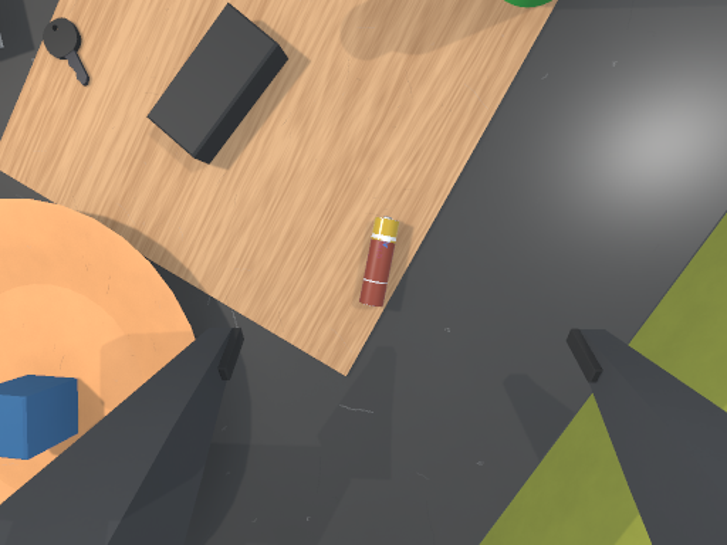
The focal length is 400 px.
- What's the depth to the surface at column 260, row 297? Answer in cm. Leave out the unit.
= 24.9
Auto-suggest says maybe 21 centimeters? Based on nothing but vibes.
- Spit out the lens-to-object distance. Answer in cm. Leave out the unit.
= 24.9
